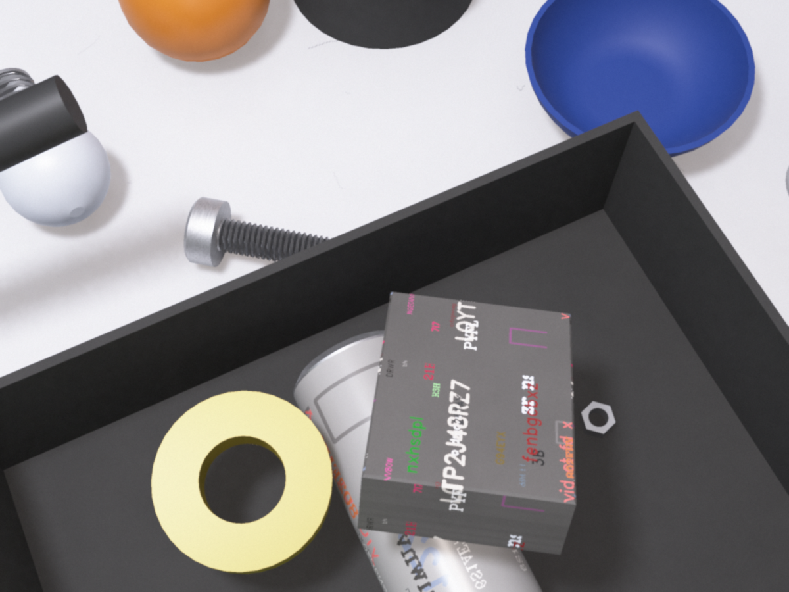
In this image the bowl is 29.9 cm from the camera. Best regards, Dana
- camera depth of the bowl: 29.9 cm
